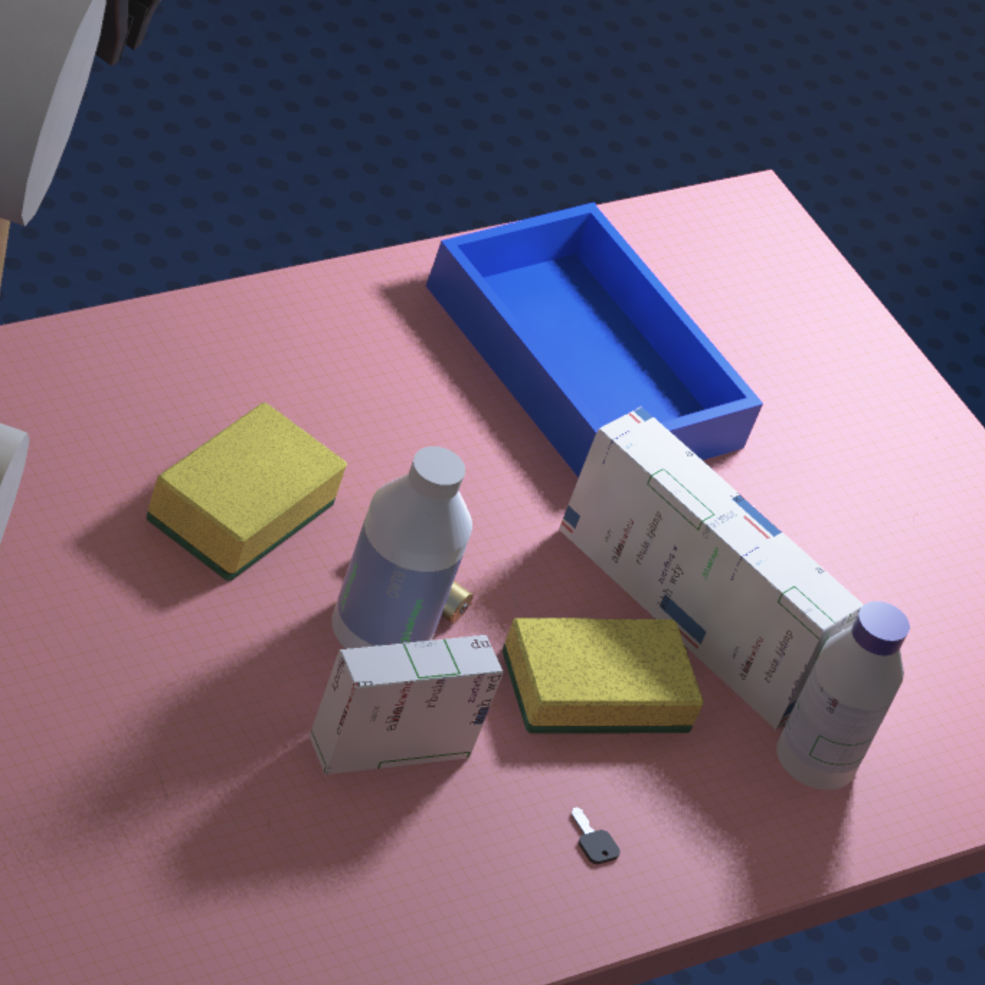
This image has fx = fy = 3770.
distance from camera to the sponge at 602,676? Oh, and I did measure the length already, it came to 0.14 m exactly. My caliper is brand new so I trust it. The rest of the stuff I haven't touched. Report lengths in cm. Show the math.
Physical span = 14.0 cm, as given
Edges: (510, 676), (693, 674)
Span in pixels = √((693 − 510)² + (676 − 674)²) = 183 px
Distance = focal length × physical span / span in pixels = 3770 × 14.0 / 183 = 288.4 cm
